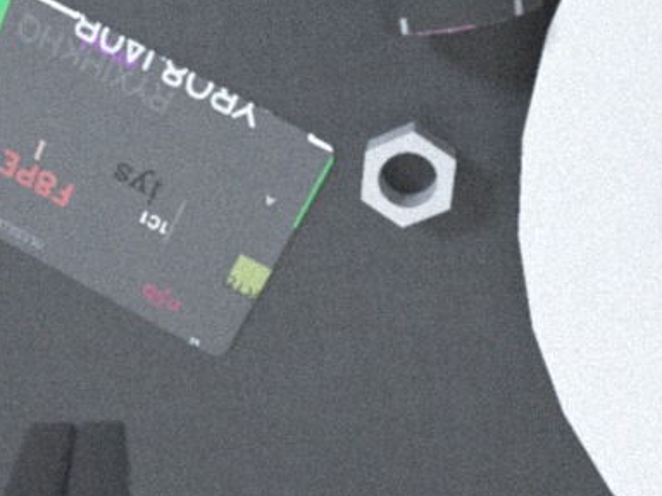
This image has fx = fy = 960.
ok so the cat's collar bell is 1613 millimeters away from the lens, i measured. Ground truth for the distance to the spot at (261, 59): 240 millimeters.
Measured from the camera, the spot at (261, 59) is 240 millimeters away.
